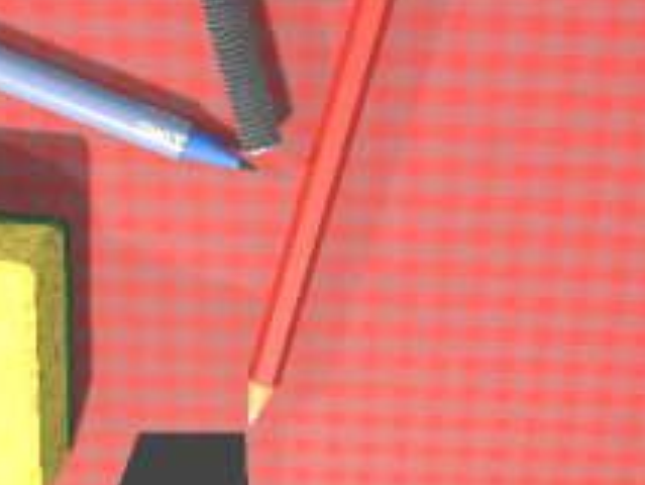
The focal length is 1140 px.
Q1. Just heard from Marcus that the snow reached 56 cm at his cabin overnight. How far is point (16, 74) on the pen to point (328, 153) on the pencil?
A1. 7 cm

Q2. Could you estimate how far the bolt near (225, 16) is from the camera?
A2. 25 cm

